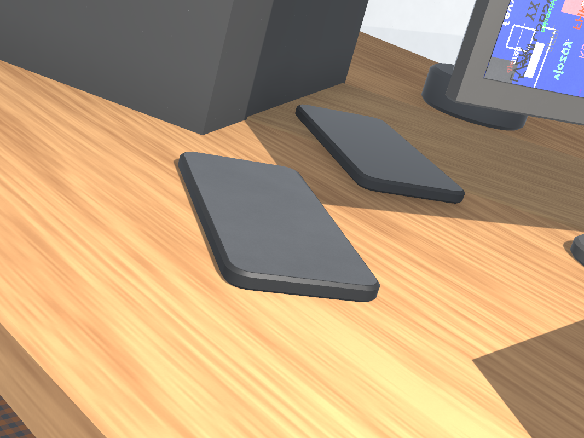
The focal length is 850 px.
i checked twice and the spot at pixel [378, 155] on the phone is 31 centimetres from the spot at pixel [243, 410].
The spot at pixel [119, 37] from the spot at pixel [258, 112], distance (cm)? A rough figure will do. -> 12 centimetres
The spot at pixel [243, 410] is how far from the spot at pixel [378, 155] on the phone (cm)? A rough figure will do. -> 31 centimetres
